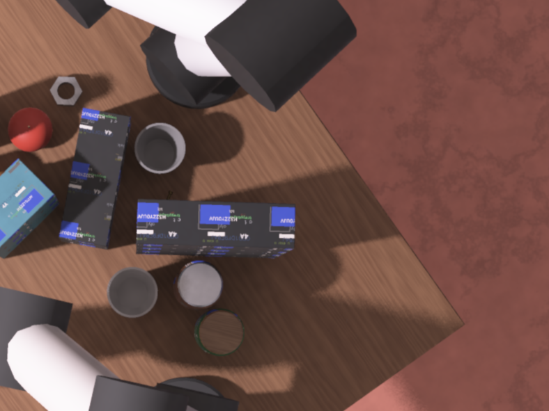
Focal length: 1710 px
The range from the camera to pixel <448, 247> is 3.2 m.
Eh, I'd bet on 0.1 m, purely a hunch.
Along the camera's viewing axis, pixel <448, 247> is 3.2 m out.
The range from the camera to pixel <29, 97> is 2.36 m.
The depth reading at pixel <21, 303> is 2.04 m.
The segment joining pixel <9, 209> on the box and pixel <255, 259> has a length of 0.37 m.
